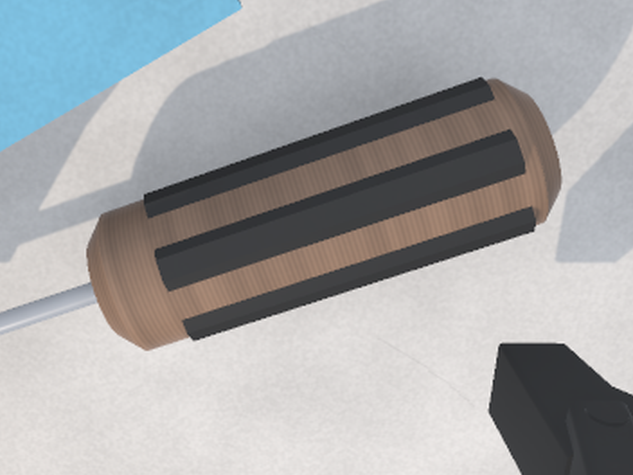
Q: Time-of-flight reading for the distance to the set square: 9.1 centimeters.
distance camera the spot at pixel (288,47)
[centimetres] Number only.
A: 11.5
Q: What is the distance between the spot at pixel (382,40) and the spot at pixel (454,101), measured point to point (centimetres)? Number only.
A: 1.6
